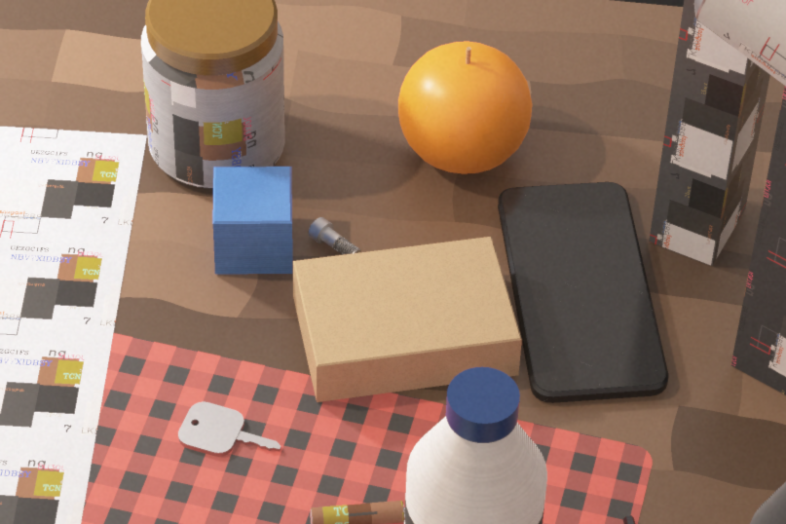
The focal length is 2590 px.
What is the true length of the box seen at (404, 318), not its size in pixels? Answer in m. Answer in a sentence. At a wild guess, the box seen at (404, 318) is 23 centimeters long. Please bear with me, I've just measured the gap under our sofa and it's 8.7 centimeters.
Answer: The true length of the box seen at (404, 318), not its pixel size, is 0.1 meters.
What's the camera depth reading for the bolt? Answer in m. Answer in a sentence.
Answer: The depth at the bolt is 1.34 meters.
